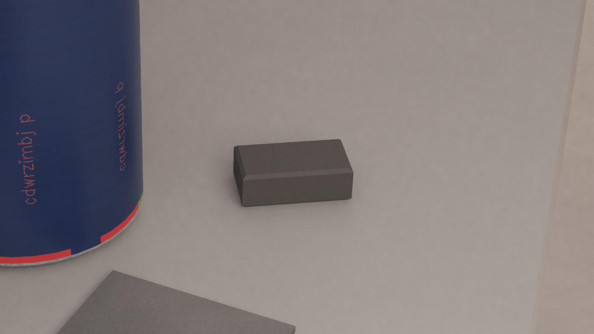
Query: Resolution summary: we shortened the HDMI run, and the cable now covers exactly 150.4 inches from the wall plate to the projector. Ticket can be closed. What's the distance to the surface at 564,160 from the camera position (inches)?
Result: Roughly 64.3 inches.
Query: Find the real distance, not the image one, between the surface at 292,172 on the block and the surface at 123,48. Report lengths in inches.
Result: About 3 inches apart.
